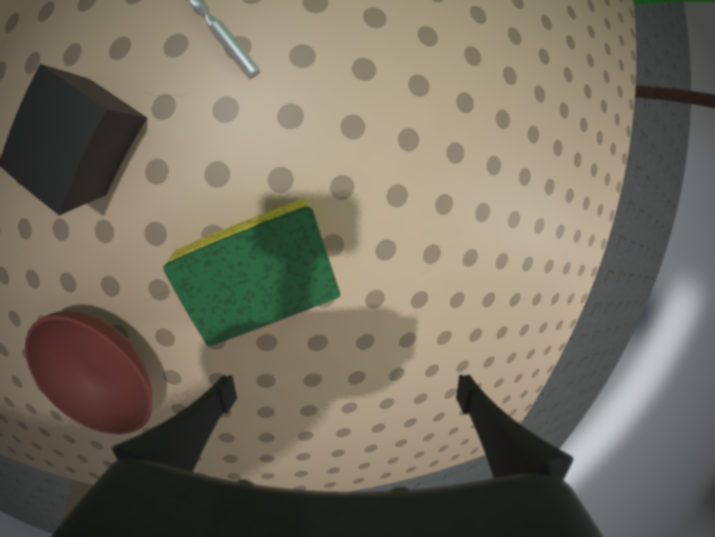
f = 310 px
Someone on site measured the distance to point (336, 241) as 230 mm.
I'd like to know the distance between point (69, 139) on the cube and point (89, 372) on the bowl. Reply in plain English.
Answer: It comes to 218 mm.
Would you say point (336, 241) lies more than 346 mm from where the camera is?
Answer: no
